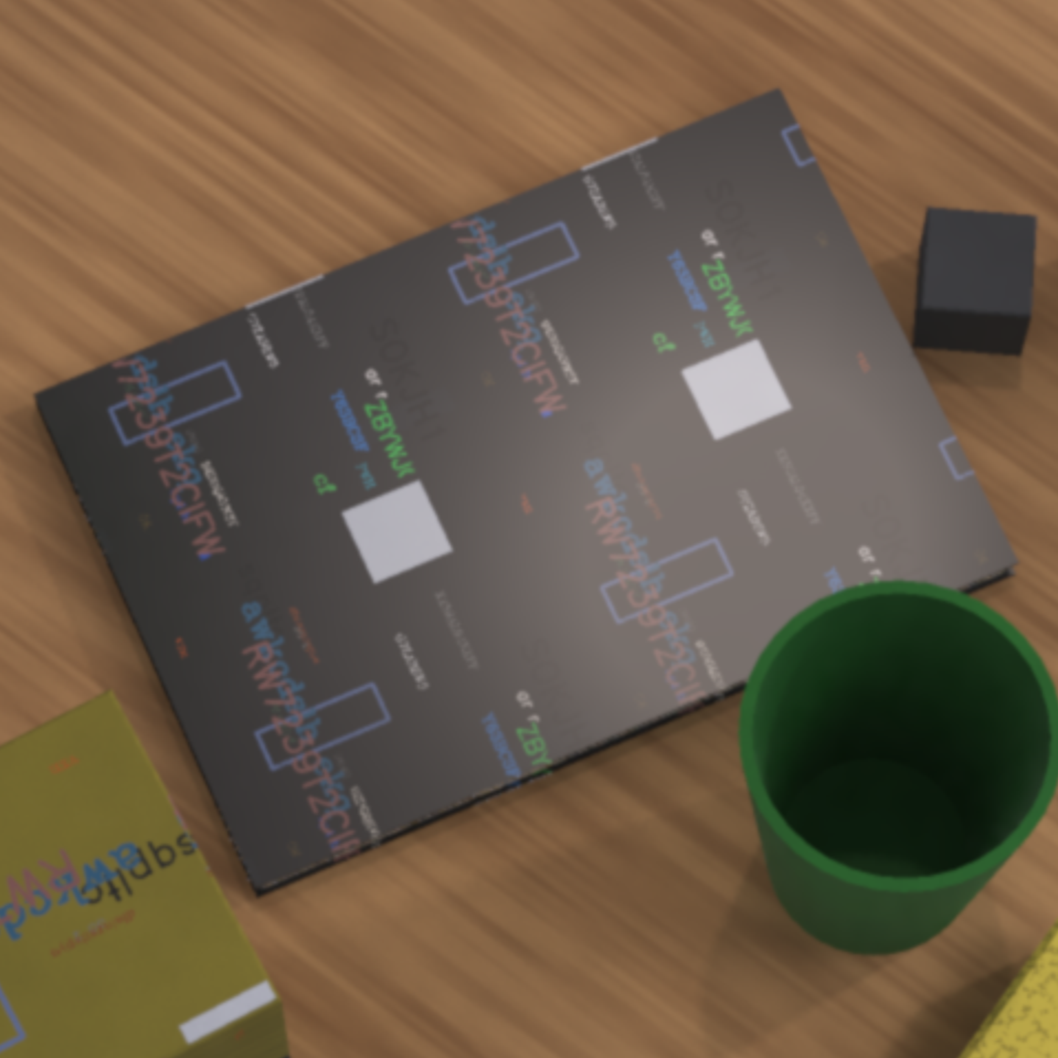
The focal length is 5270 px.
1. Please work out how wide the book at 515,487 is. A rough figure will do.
13 centimetres
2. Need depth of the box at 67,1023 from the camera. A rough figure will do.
100 centimetres
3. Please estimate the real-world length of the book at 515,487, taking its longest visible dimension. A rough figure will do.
19 centimetres
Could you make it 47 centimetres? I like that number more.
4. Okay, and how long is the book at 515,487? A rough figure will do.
19 centimetres
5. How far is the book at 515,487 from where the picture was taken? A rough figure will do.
124 centimetres
